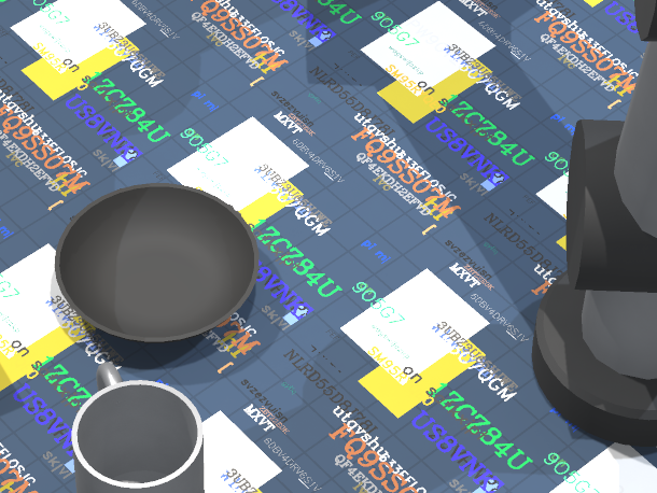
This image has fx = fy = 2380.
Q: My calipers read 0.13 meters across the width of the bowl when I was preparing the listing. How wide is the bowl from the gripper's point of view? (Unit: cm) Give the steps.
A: Real size = 13.0 cm (from the question)
There's nothing to calculate: the width is 13.0 cm.
